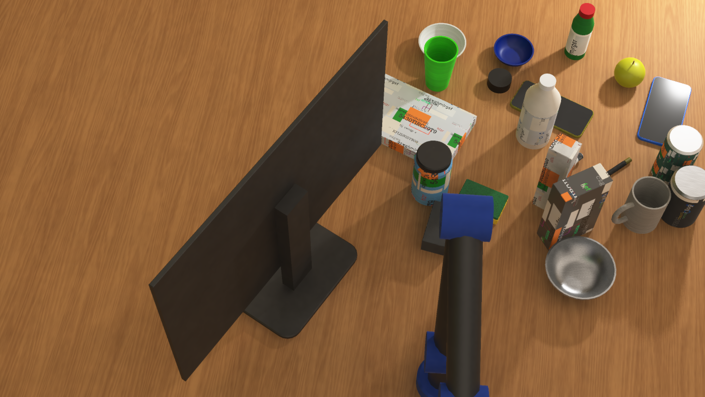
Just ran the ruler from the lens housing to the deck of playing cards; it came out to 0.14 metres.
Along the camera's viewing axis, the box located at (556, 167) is 1.88 metres out.
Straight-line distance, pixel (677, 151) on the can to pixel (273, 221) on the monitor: 0.76 metres.
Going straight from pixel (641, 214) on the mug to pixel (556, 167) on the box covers 0.19 metres.
